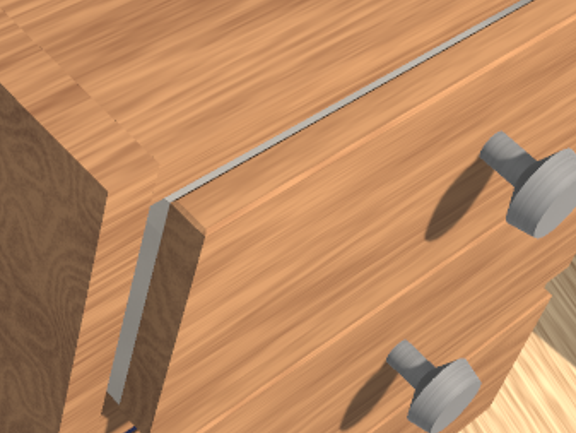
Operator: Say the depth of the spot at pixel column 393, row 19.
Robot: about 37.7 cm
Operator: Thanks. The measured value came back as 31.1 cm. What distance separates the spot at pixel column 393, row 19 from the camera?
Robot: 31.1 cm
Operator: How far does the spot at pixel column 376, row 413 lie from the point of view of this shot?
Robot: about 47.5 cm
